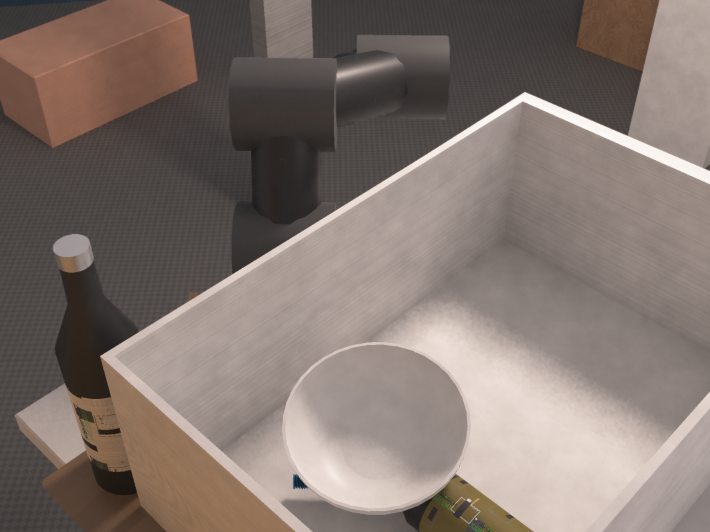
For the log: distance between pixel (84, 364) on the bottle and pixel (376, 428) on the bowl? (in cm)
That's roughly 28.9 centimeters.
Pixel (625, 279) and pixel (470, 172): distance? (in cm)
Approximately 23.4 centimeters.
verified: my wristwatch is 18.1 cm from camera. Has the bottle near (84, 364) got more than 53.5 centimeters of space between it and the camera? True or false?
True
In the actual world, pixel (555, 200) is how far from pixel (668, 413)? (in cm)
Roughly 29.2 centimeters in a straight line.
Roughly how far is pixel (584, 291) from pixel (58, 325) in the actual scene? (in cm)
Roughly 149.3 centimeters.
